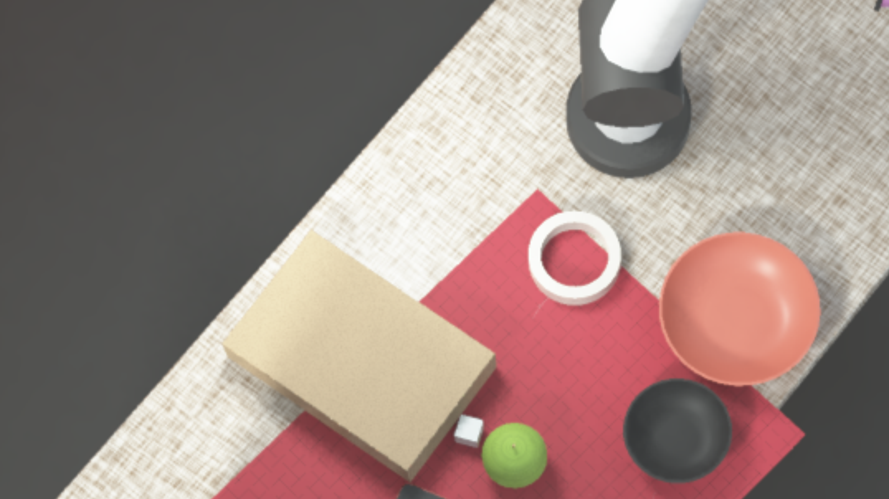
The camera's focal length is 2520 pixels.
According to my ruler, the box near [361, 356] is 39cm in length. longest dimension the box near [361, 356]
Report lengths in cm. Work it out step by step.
Actual size ≈ 39.0 cm (your figure)
No estimate is needed, so the answer is 39.0 cm.
